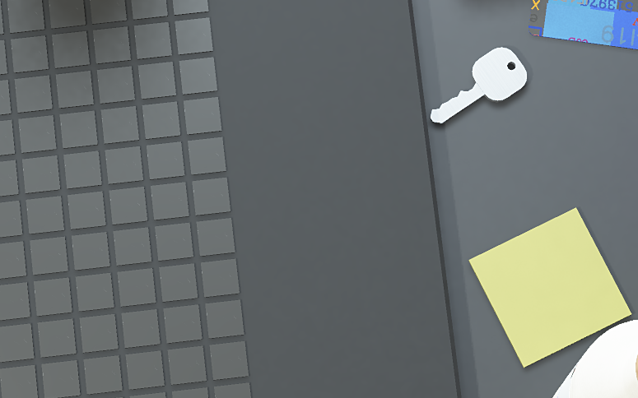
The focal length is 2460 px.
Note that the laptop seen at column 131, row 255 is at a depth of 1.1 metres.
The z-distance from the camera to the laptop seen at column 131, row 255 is 1.1 metres.
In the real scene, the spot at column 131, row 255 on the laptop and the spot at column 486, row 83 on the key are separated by 0.18 metres, point to point.
